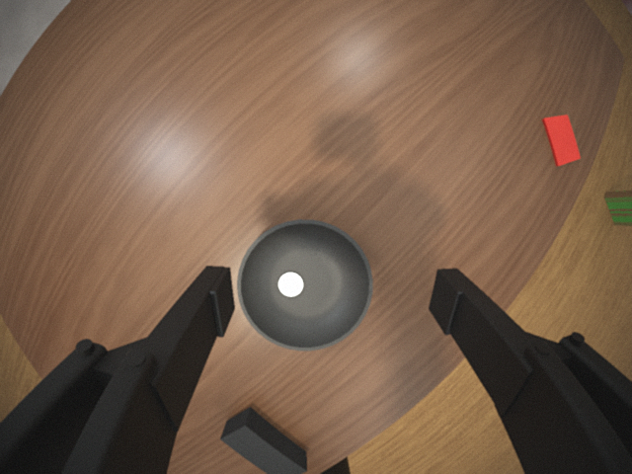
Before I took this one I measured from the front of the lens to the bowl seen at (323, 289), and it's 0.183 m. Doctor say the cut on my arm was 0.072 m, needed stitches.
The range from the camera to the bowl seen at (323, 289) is 0.183 m.
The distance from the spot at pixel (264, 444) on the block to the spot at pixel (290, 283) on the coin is 0.128 m.
